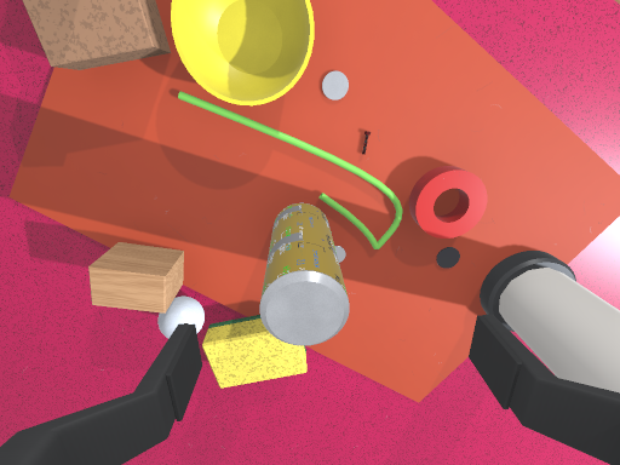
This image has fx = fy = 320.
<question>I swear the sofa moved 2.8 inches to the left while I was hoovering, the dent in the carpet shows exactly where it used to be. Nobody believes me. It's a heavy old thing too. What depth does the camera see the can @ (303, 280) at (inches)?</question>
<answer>Approximately 7 inches</answer>
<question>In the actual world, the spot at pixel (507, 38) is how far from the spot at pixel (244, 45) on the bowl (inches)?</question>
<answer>Approximately 8.2 inches</answer>
